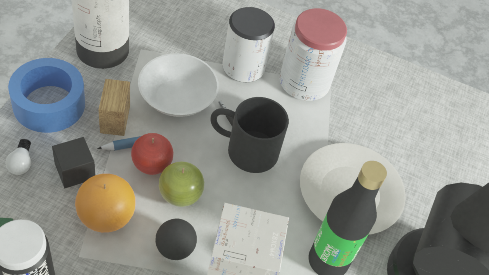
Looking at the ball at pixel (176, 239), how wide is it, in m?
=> 0.055 m wide.
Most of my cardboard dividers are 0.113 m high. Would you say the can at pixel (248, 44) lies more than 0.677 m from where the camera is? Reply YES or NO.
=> YES
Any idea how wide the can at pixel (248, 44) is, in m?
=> Maybe 0.071 m.
